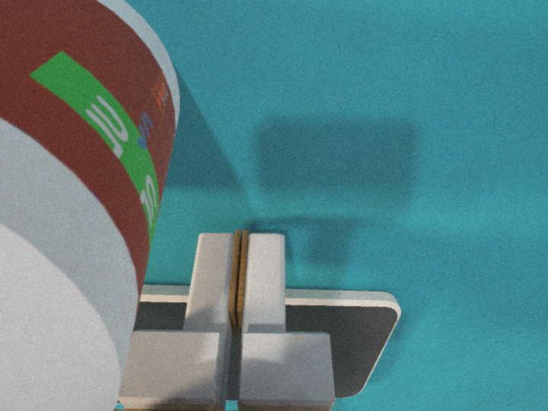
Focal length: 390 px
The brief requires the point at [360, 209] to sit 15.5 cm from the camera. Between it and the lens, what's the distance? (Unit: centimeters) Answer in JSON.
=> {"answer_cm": 14.3}
